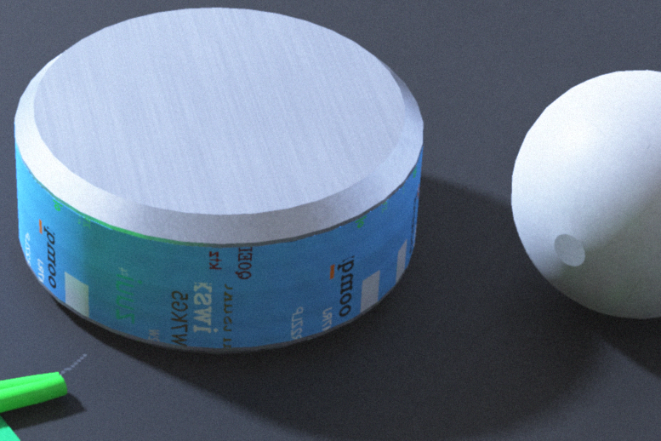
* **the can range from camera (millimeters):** 436
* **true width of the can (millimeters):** 82
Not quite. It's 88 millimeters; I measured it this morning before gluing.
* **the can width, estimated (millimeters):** 88
